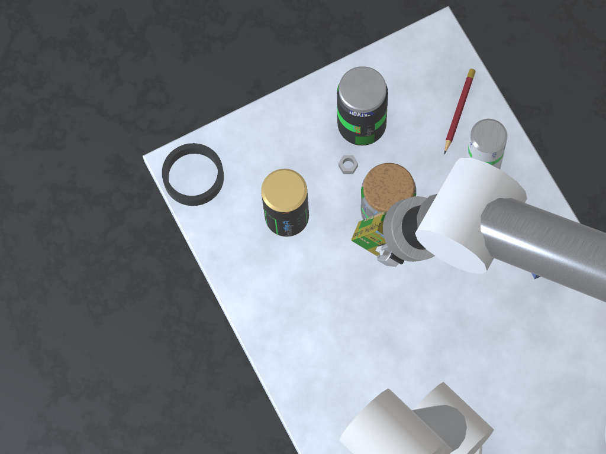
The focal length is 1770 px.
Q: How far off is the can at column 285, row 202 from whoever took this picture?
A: 2.52 m
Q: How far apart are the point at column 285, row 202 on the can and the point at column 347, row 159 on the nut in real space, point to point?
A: 0.18 m
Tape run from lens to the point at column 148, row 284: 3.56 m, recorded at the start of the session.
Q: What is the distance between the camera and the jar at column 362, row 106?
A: 2.54 m
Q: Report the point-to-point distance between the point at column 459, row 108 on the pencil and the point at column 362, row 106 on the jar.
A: 0.2 m
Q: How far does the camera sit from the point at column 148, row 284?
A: 3.56 m
